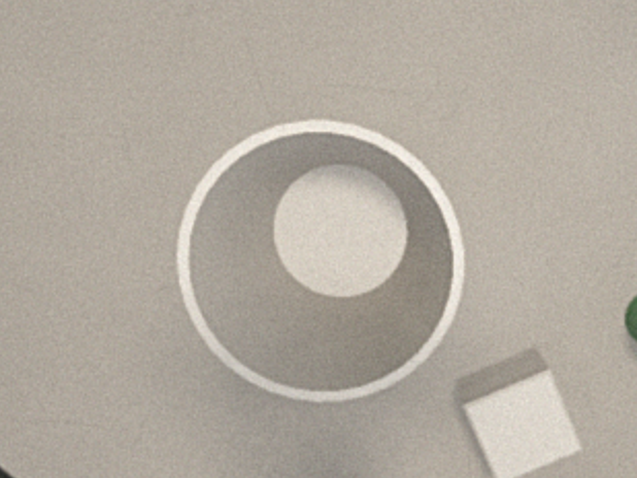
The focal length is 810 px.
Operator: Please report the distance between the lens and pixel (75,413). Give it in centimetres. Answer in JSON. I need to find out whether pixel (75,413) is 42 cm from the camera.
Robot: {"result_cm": 34.5}
